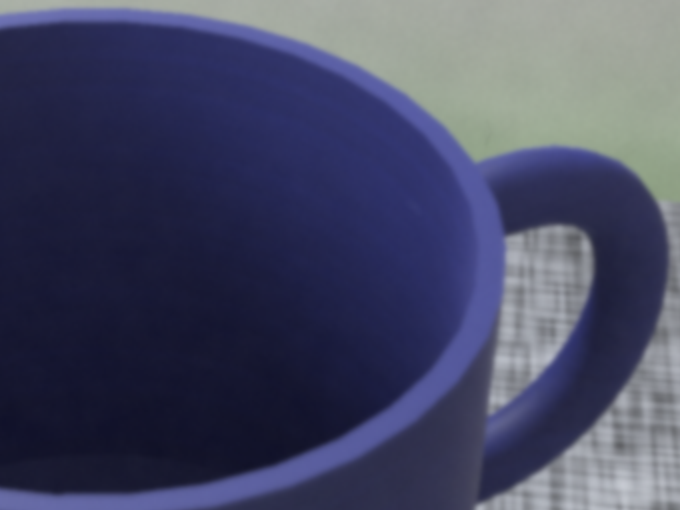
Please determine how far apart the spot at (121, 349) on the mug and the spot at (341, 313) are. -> 3.6 cm.
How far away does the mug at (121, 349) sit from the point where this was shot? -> 31.8 cm.
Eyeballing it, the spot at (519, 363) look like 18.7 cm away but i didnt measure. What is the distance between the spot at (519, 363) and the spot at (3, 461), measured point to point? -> 8.4 cm.
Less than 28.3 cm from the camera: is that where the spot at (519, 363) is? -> No.
